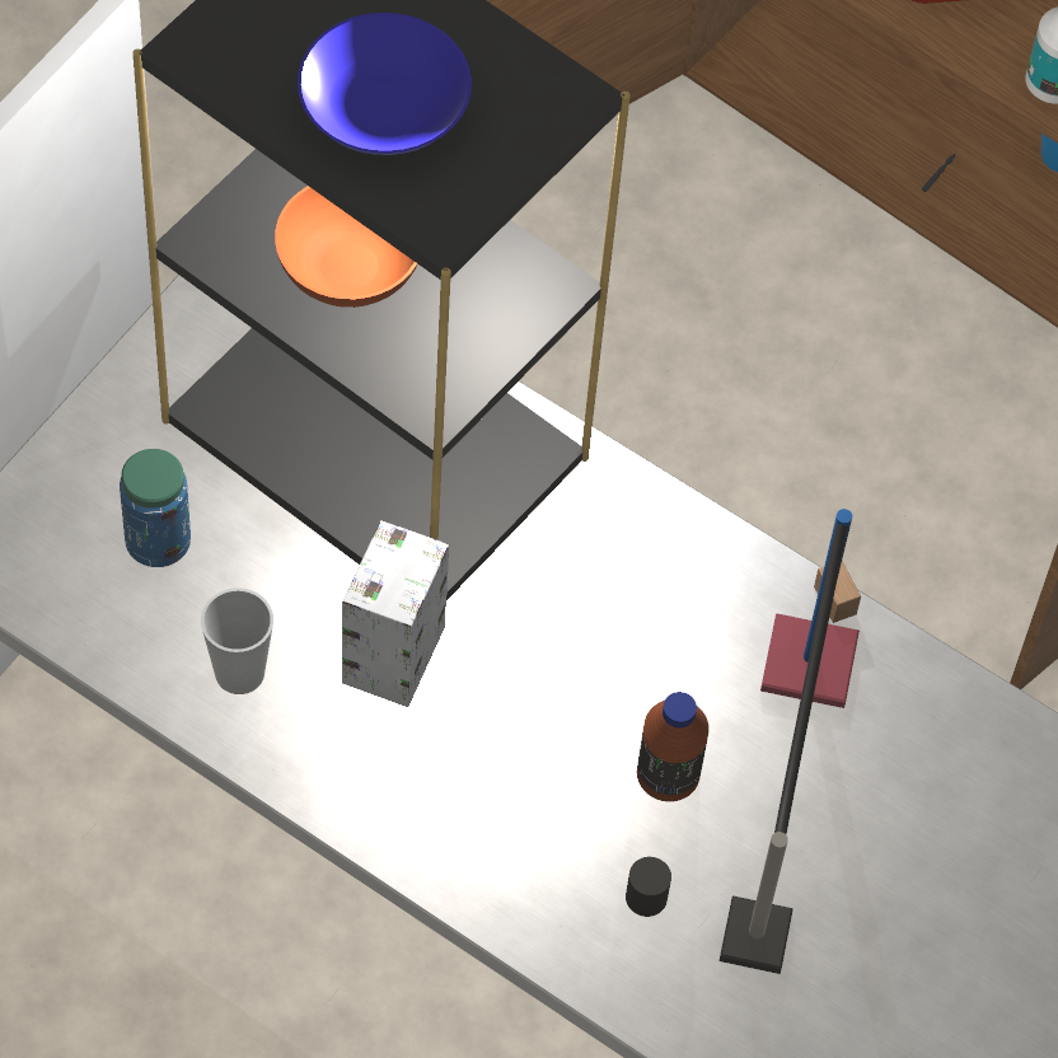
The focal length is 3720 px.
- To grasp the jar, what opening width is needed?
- 6 cm
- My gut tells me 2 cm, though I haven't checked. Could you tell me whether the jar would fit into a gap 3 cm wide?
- No
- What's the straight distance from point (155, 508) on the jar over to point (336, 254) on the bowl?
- 30 cm
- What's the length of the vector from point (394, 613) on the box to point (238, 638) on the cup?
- 20 cm
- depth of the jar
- 346 cm
